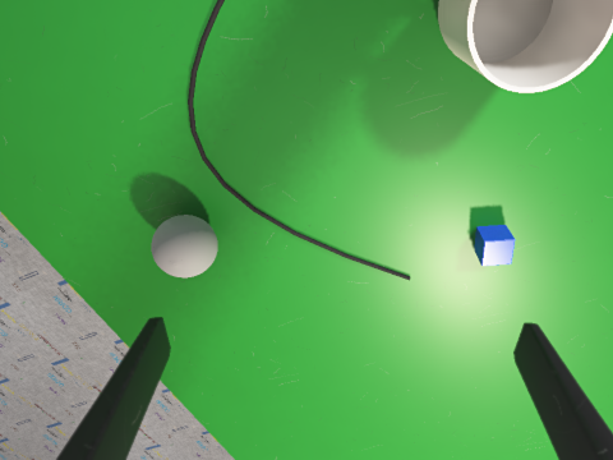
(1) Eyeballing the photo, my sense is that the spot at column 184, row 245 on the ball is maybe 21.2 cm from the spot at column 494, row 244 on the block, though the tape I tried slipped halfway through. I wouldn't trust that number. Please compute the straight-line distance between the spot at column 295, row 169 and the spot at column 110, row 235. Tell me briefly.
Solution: About 19.6 cm apart.
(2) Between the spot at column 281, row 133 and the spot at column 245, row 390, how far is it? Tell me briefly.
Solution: Roughly 33.5 cm.
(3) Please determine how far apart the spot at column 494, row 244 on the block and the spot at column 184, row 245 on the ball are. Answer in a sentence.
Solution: I get 27.2 cm.
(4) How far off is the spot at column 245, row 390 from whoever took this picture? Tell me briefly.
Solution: About 53.9 cm from the camera.
